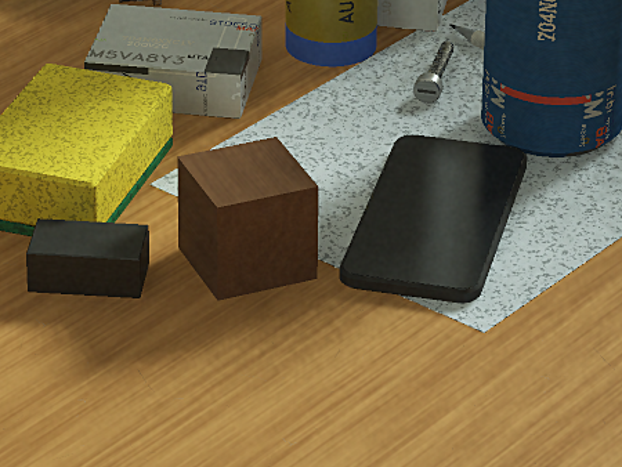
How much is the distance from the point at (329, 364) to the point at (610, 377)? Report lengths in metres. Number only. 0.13
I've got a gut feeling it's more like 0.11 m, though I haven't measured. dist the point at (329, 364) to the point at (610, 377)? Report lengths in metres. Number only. 0.13
